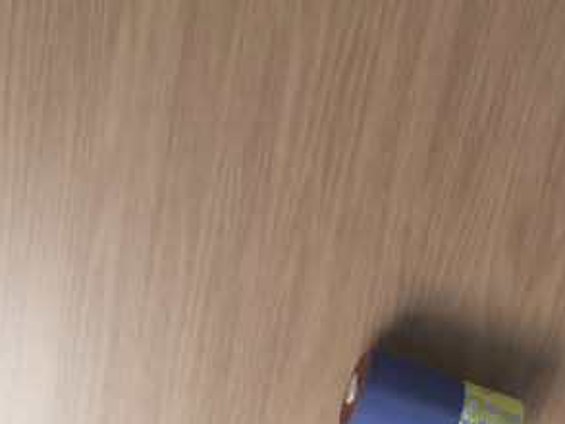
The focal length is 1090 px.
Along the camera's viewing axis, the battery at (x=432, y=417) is 388mm out.
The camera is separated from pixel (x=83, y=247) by 407mm.
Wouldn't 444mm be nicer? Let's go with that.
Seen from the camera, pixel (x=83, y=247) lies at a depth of 407mm.
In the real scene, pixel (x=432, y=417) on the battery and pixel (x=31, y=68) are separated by 188mm, point to point.
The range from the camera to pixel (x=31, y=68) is 387mm.
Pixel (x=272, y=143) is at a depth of 392mm.
